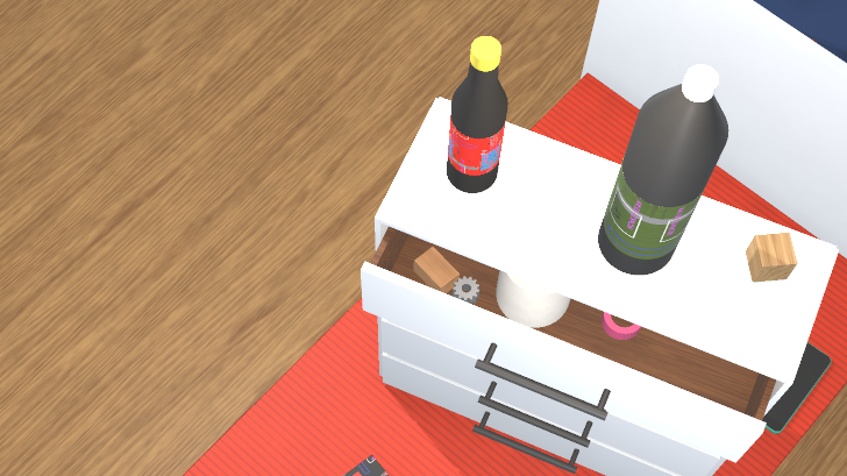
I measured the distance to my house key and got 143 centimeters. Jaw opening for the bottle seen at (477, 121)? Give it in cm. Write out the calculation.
Depth ≈ 125.0 cm
Opposite edges: (450, 112), (505, 117)
Size in pixels = √((505 − 450)² + (117 − 112)²) = 55 px
Focal length ≈ 1190 px
Actual size = depth × size in pixels / focal length = 125.0 × 55 / 1190 = 5.8 cm
